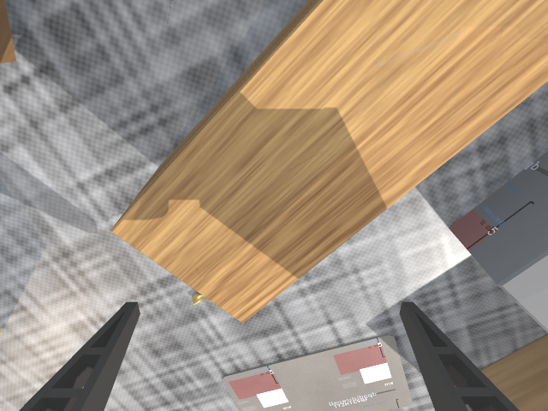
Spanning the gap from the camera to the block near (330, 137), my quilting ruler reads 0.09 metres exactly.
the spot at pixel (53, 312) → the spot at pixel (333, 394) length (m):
0.16
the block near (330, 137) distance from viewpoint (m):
0.09
